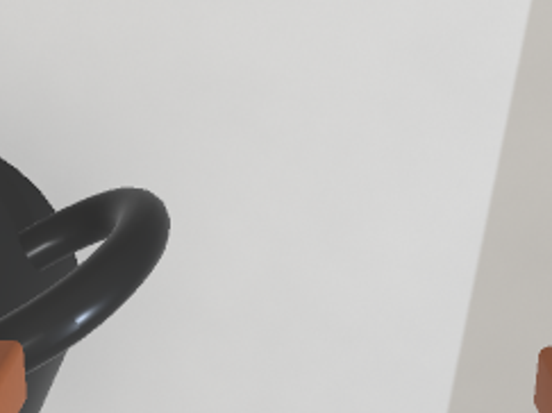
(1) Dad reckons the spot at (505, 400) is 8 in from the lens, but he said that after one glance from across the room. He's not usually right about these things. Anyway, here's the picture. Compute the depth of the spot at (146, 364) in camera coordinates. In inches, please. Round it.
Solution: The spot at (146, 364) has a depth from the camera of 10 in.
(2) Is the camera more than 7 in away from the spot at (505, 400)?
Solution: yes
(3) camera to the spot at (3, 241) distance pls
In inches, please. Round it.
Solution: The spot at (3, 241) sits 8 in from the camera.
